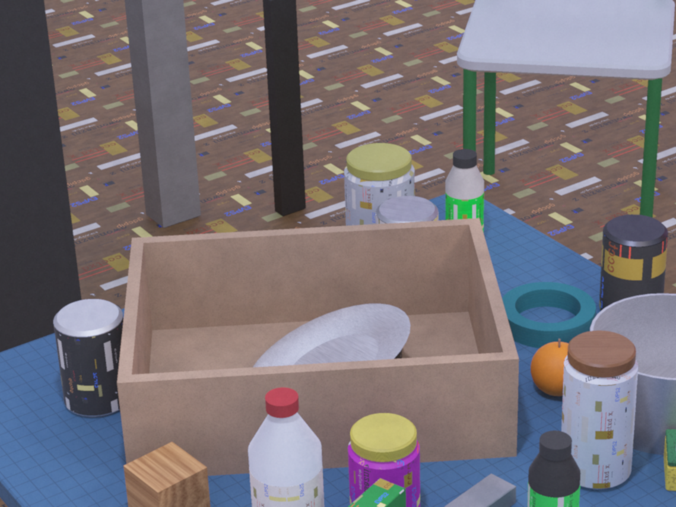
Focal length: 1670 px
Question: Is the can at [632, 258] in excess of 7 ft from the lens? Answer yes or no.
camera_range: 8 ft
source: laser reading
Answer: Yes

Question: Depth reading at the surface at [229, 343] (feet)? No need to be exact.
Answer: 8

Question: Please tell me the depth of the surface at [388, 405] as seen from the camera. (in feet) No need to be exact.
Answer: 7

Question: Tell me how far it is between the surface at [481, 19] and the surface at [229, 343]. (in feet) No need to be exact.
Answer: 8

